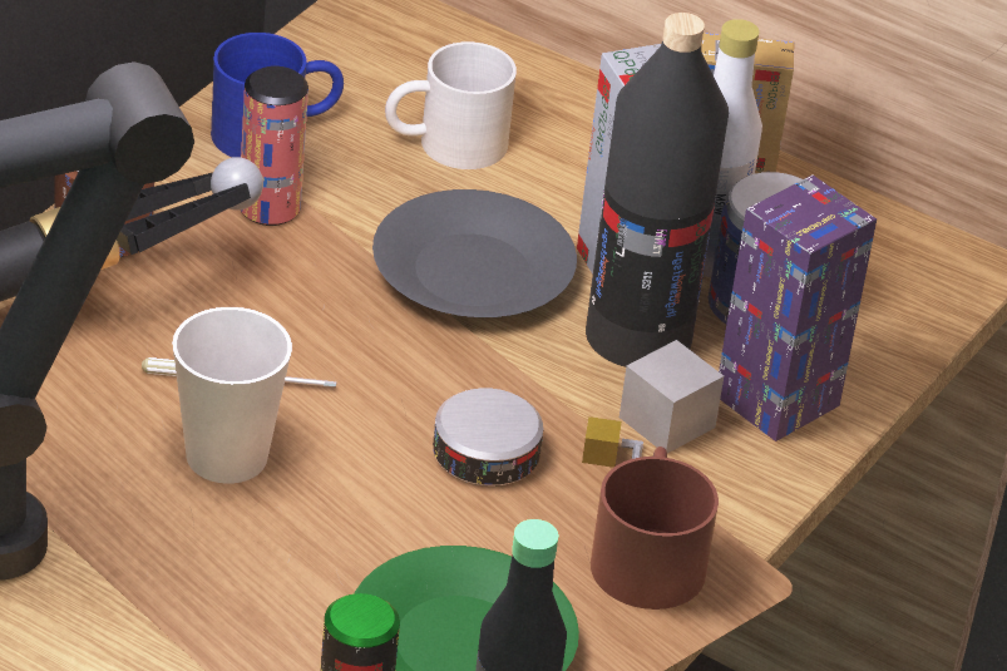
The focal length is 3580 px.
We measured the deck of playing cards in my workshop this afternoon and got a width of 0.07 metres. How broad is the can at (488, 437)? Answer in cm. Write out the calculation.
Distance ≈ 279.9 cm
Opposite edges: (434, 431), (541, 443)
Size in the image = √((541 - 434)² + (443 - 431)²) = 108 px
True size = distance × size in the image / focal length = 279.9 × 108 / 3580 = 8.4 cm
